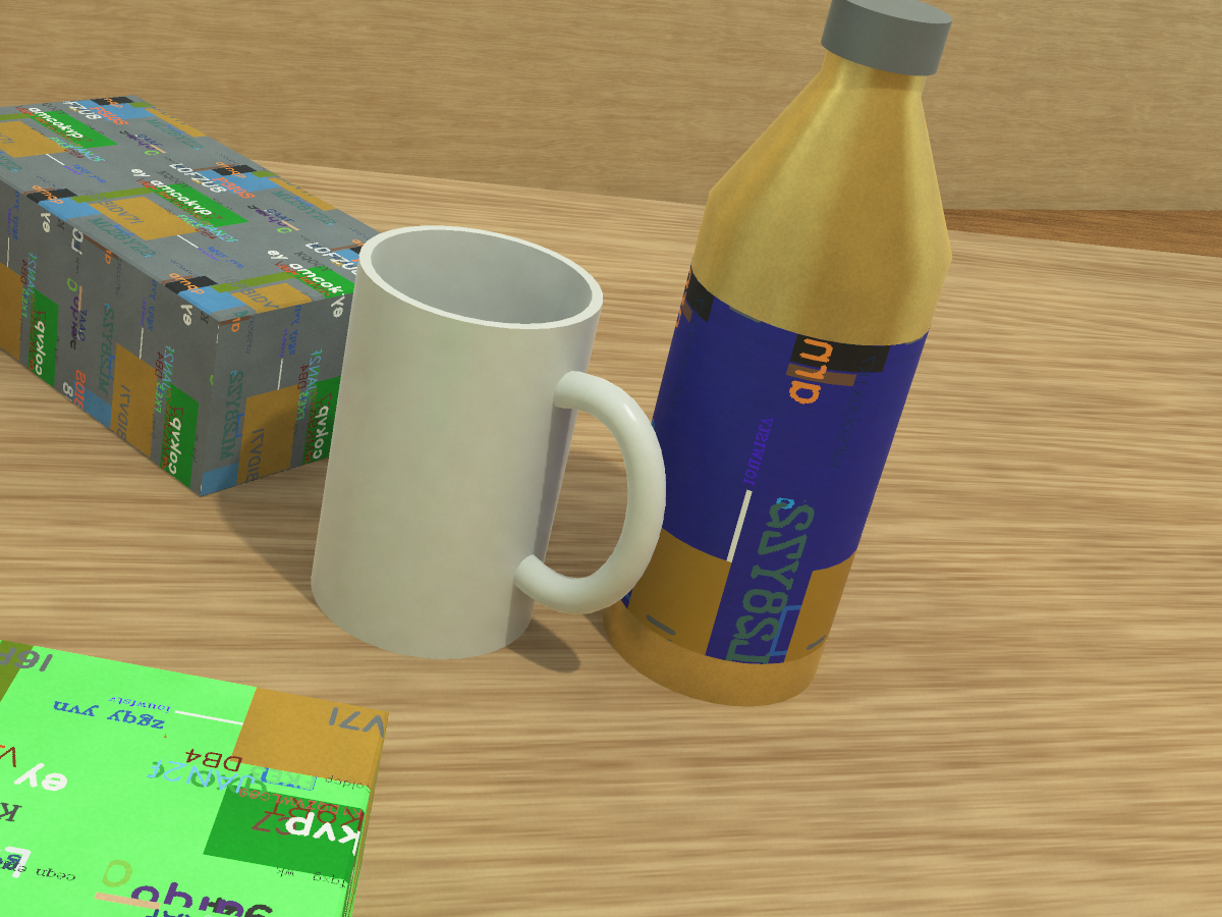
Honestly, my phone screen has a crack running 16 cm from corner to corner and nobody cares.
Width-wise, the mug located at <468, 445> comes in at 9.2 cm.
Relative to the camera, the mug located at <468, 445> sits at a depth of 42.5 cm.
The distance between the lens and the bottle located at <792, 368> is 41.8 cm.
